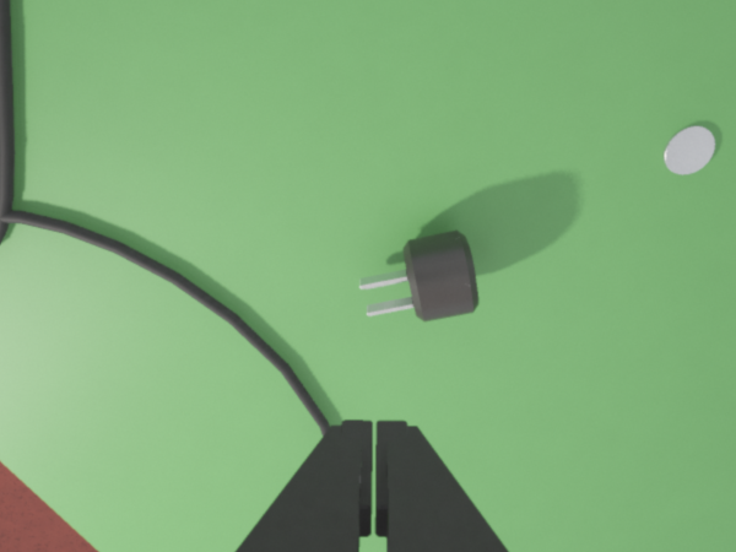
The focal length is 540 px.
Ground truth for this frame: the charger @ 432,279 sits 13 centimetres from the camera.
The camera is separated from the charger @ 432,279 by 13 centimetres.
